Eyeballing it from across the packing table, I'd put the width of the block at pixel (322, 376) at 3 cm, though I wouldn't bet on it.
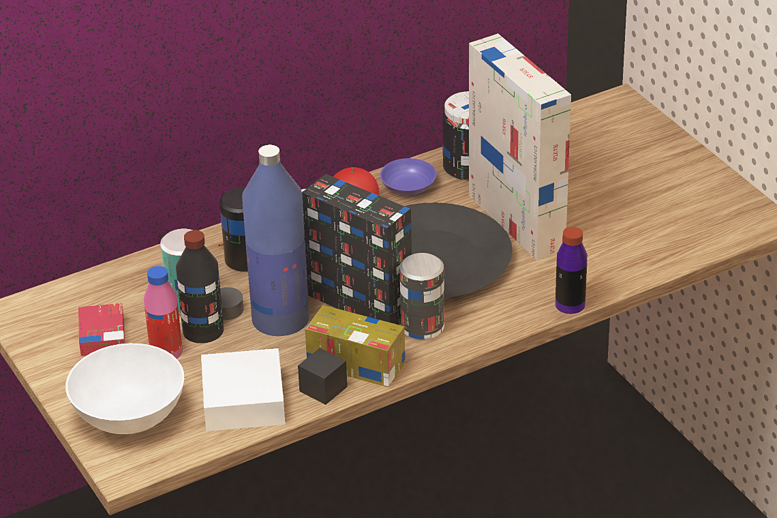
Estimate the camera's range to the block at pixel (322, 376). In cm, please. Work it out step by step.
True span: about 7.9 cm
Edges: (299, 364), (345, 387)
Span in pixels = sqrt((345 - 299)^2 + (387 - 364)^2) = 51 px
Focal length: about 2110 px
Distance = focal length * true span / span in pixels = 2110 * 7.9 / 51 = 326.8 cm
